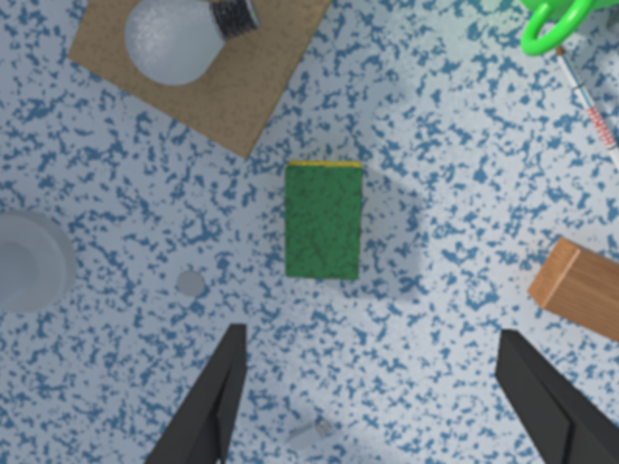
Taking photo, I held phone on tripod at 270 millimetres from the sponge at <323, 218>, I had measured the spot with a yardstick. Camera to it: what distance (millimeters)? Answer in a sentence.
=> It's 270 millimetres away.
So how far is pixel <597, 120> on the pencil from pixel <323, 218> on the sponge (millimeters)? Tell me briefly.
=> 157 millimetres
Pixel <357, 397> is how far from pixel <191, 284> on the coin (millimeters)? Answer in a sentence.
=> I get 132 millimetres.
